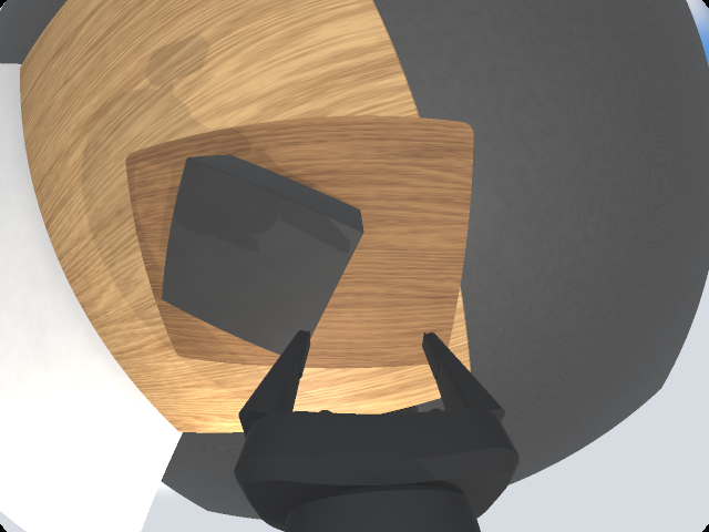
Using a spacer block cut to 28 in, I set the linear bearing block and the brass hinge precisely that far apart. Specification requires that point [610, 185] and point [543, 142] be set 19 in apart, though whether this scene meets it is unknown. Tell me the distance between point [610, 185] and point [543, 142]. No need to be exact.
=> 25 in.
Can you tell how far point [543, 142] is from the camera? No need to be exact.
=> 40 in.
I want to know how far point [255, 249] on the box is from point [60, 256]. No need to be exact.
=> 21 in.
